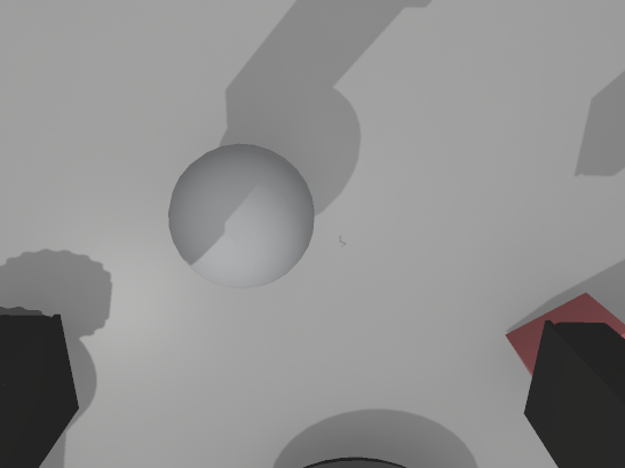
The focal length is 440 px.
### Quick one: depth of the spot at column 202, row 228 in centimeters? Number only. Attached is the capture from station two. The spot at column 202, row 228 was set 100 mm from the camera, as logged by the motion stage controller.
10

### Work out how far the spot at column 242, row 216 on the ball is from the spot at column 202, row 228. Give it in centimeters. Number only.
1

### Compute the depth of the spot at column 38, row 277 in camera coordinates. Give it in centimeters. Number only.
14.6

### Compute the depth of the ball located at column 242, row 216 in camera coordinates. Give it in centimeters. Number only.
9.9

